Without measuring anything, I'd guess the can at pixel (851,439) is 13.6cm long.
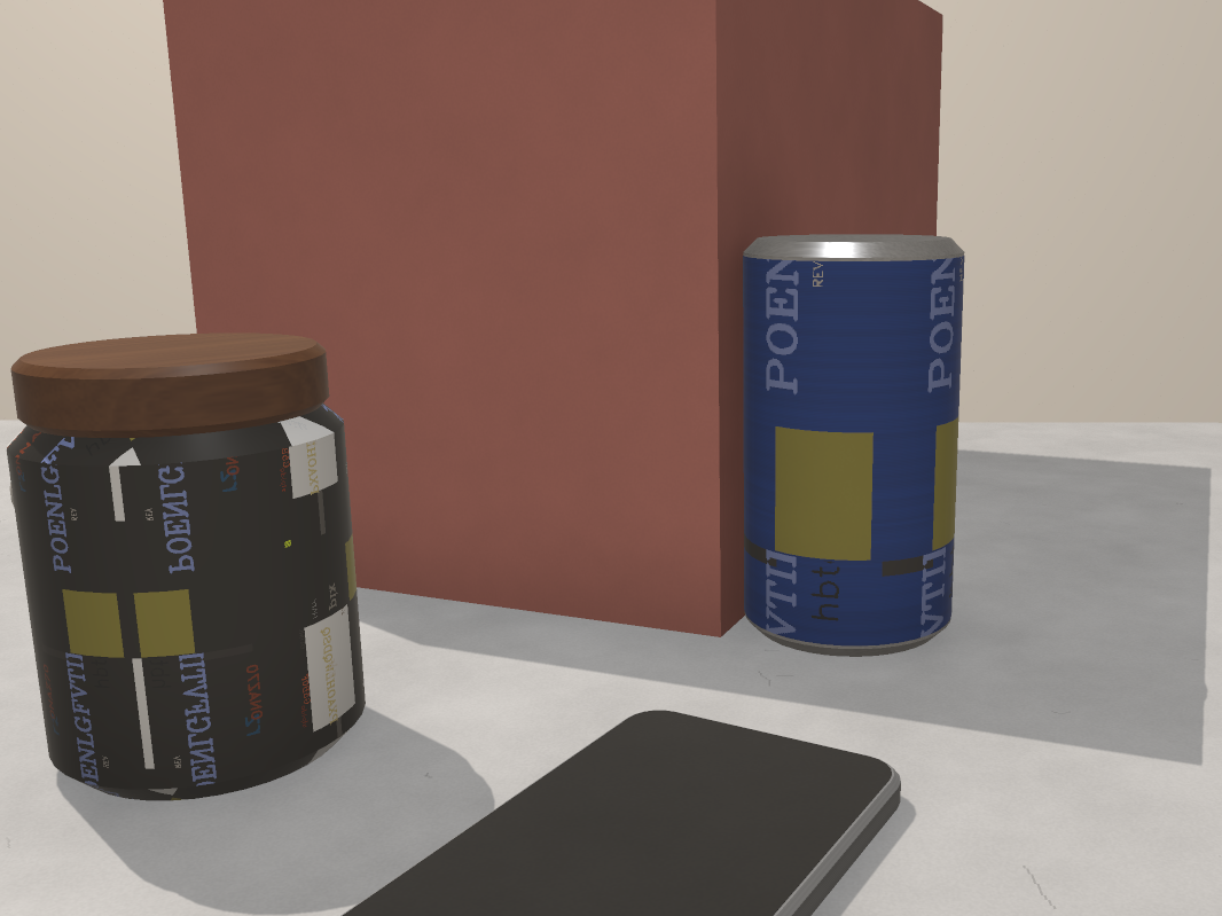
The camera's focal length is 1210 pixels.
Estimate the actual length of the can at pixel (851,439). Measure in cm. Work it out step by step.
Depth ≈ 34.6 cm
Edges: (853, 234), (853, 656)
Size in the image = 656 - 234 = 422 px
Actual size = depth × size in the image / focal length = 34.6 × 422 / 1210 = 12.1 cm
